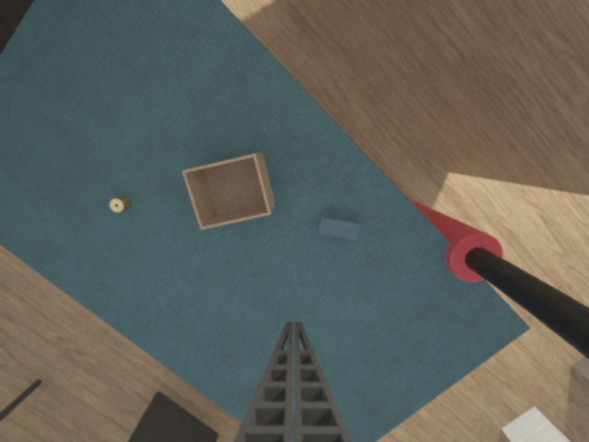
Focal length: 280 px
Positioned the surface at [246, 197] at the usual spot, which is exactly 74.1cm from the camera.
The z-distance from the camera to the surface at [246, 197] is 74.1cm.
